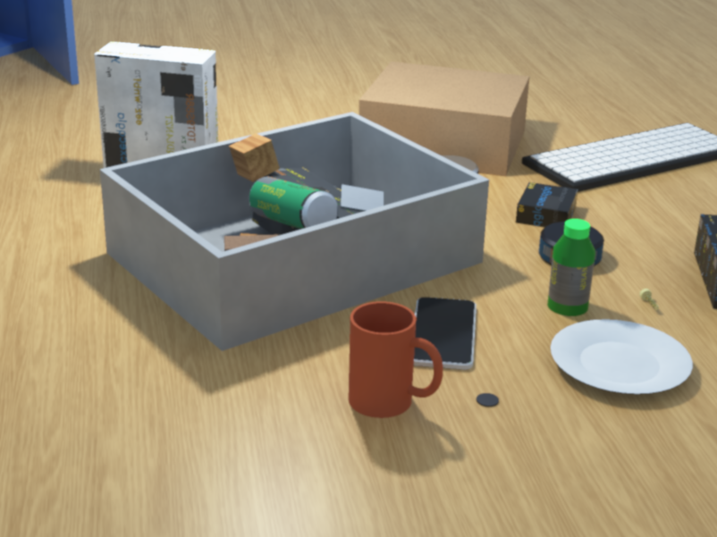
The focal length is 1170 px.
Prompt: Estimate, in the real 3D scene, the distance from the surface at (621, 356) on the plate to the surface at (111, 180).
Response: 0.67 meters

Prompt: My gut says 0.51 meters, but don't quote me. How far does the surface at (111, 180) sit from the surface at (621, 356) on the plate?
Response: 0.67 meters

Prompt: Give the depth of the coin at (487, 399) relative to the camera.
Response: 1.27 meters

